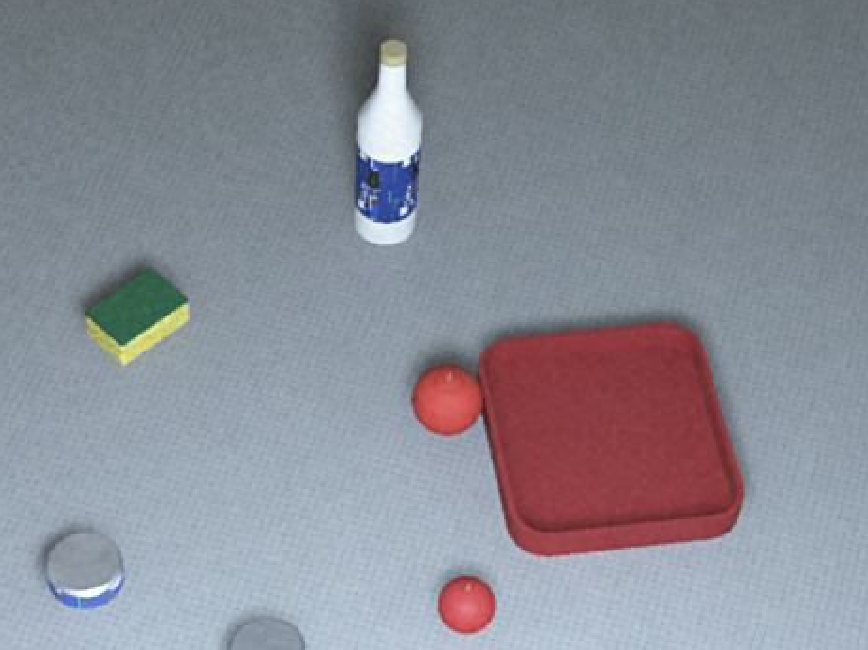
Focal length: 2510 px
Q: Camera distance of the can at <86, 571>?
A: about 276 cm
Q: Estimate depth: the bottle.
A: about 297 cm
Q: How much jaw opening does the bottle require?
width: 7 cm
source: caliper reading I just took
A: 7 cm
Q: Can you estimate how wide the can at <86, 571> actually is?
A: about 8 cm
